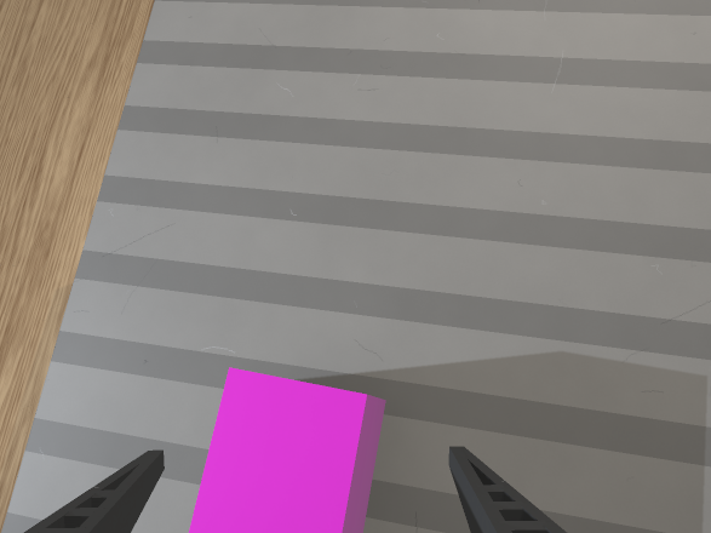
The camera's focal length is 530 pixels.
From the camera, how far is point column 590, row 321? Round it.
The distance from the camera to point column 590, row 321 is 26 cm.

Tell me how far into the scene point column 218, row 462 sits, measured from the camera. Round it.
The distance from the camera to point column 218, row 462 is 19 cm.

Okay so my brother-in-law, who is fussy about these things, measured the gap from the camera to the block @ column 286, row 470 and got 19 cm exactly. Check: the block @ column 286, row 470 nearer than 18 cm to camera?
nope

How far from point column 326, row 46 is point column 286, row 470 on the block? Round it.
Measured in 3D, the distance from point column 286, row 470 on the block to point column 326, row 46 is 26 cm.

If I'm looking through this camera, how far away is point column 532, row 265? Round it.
The distance between the lens and point column 532, row 265 is 28 cm.

